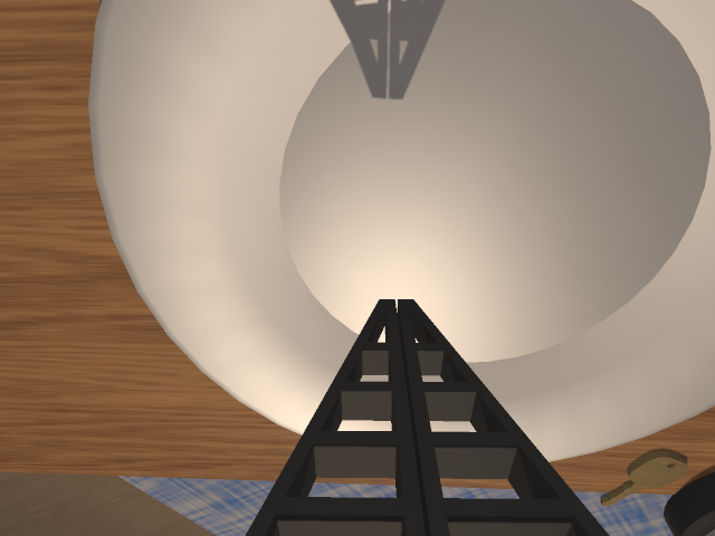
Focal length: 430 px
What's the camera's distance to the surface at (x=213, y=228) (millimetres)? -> Roughly 157 mm.
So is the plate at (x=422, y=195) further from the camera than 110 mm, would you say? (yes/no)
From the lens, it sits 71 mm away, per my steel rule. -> no
